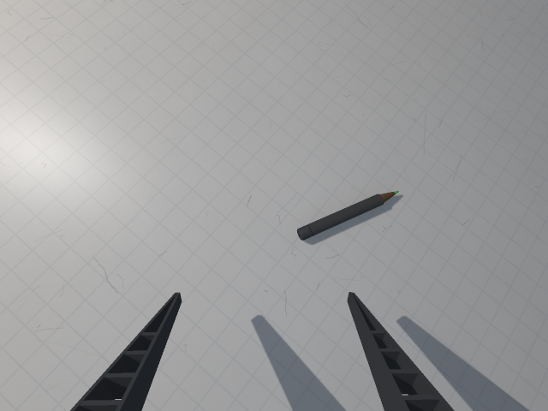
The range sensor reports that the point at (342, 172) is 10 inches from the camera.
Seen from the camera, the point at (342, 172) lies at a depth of 10 inches.
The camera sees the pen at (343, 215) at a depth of 9 inches.
